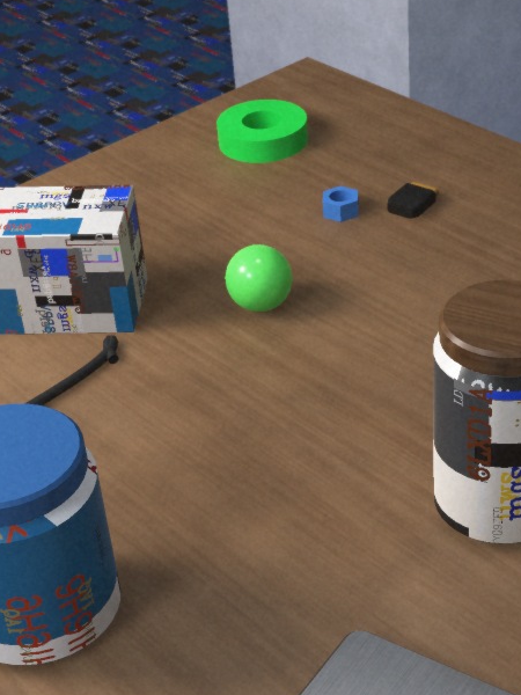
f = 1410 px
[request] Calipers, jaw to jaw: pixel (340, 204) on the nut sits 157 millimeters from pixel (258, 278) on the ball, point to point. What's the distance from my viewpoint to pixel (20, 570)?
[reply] 751 millimeters.
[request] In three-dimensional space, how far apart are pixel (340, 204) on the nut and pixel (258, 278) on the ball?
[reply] 157 millimeters.
